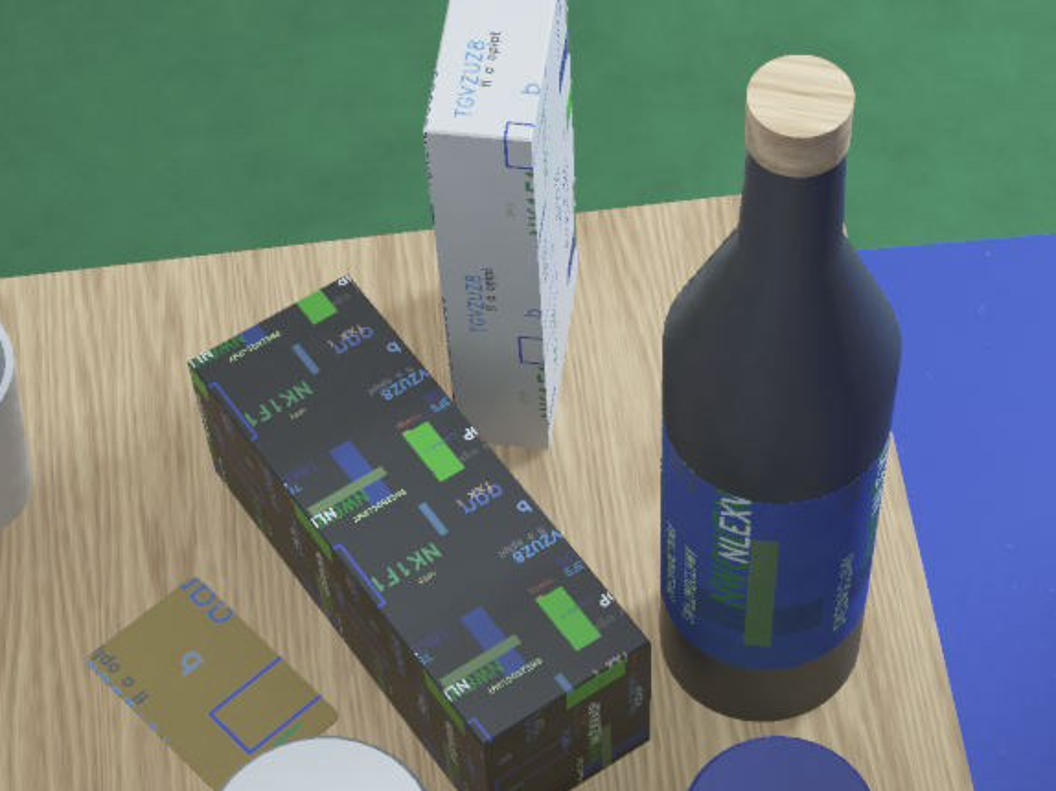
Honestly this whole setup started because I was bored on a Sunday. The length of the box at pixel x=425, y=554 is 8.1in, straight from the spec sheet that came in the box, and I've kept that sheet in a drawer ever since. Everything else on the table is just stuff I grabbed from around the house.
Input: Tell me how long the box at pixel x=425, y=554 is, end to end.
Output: 8.1in
